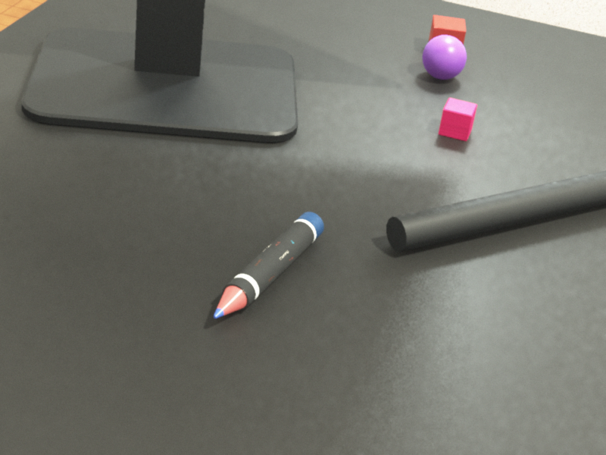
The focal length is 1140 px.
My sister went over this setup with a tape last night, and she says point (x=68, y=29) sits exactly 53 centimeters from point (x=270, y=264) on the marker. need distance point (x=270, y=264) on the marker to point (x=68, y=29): 53 centimeters
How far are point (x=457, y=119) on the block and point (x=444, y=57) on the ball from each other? 13.6 centimeters
